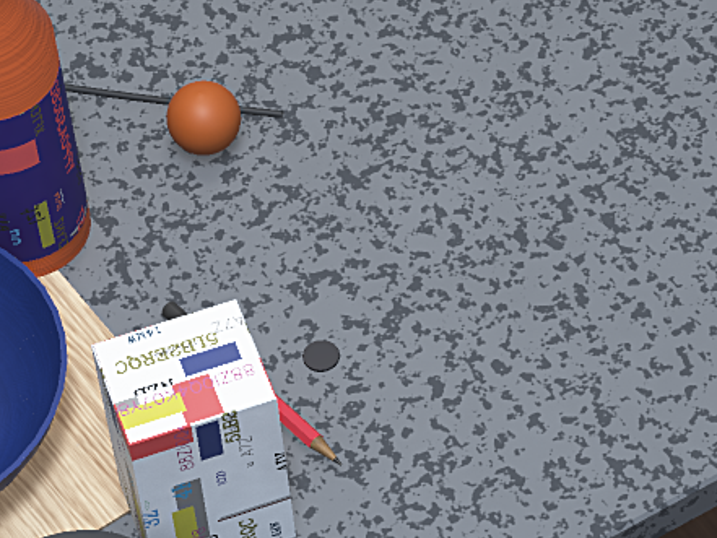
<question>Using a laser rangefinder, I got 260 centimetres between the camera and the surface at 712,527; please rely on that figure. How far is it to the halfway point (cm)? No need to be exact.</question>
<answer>130</answer>
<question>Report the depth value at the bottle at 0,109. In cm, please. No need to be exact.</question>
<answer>166</answer>
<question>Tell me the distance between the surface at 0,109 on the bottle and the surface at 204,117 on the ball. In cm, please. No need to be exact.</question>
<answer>16</answer>
